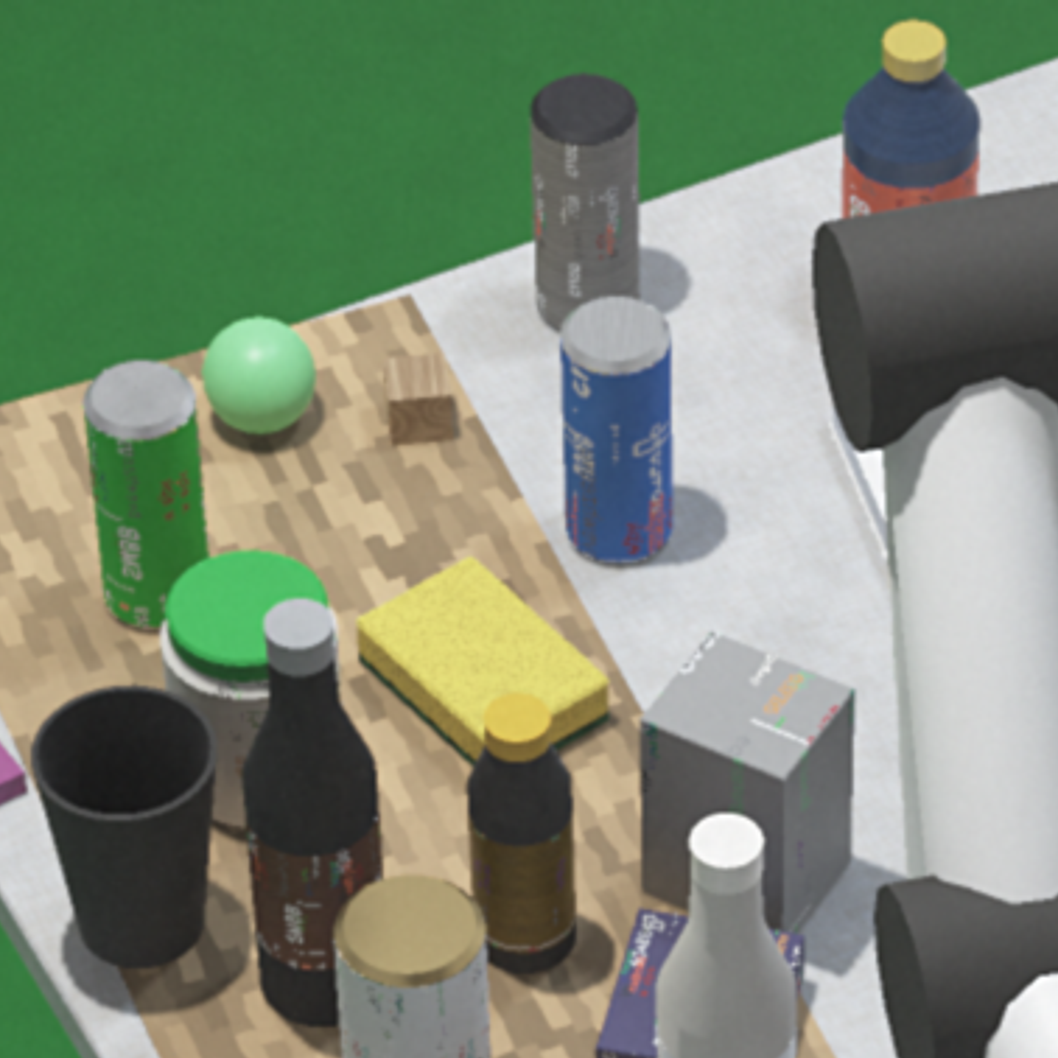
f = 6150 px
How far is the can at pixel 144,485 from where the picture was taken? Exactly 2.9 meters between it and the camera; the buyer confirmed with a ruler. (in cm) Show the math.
Depth = 290.0 cm (your figure)
Answer: 290.0 cm
